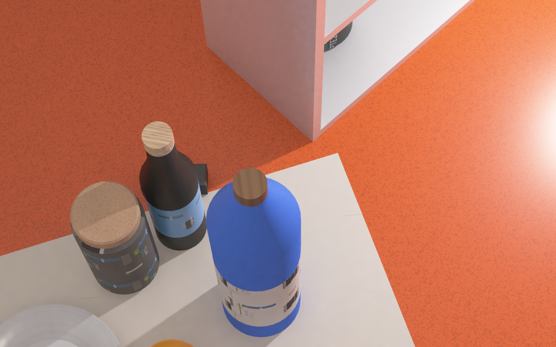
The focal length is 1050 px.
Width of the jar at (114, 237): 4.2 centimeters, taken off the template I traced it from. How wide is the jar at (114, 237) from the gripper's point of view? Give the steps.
Actual size ≈ 4.2 cm (given)
No estimate is needed, so the answer is 4.2 cm.
